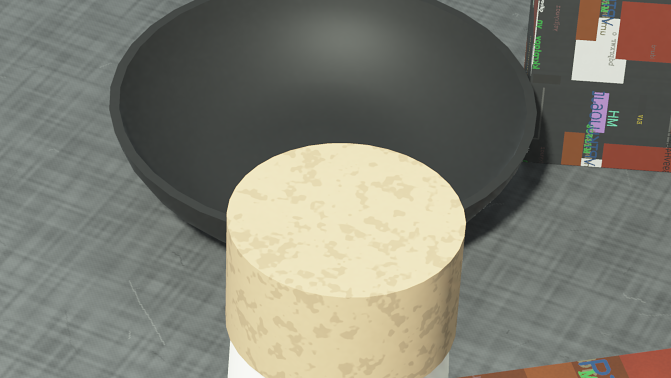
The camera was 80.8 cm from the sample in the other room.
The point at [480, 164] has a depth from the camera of 79.6 cm.
